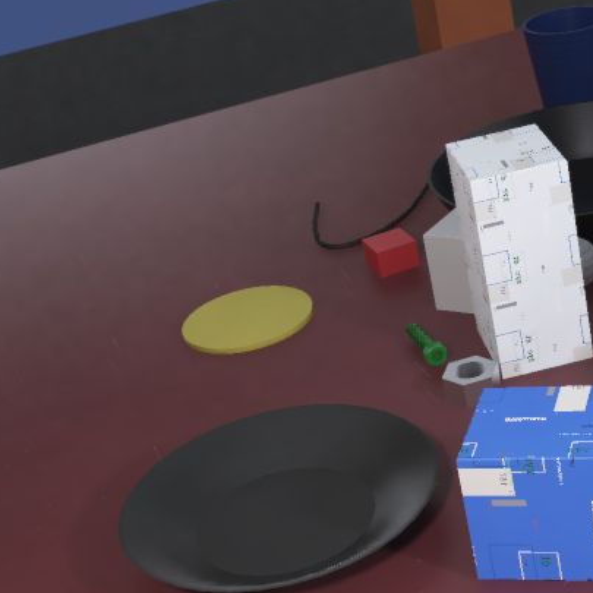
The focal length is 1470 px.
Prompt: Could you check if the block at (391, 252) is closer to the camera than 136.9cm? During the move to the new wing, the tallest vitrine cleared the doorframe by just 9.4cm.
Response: yes

